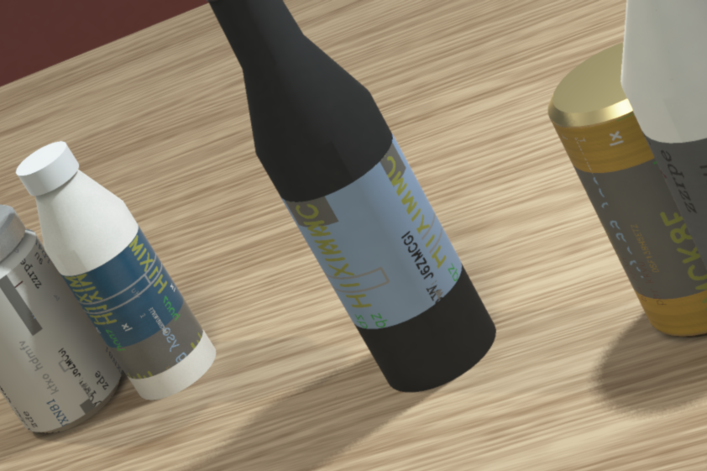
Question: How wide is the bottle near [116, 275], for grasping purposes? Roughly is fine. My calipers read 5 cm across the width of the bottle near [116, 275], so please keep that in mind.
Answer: 5 cm wide.

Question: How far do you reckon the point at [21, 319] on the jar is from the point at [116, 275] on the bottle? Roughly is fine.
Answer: Straight line: 6 cm.

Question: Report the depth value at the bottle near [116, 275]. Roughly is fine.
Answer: It's 111 cm away.

